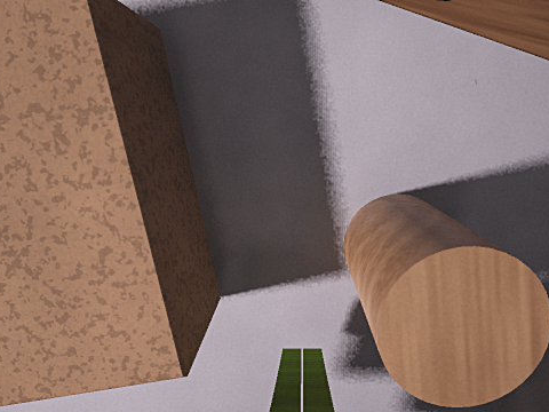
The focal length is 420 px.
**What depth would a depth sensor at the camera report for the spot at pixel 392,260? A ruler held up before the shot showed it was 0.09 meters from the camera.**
0.09 meters

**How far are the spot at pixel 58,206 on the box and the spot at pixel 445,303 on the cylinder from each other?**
approximately 0.085 meters

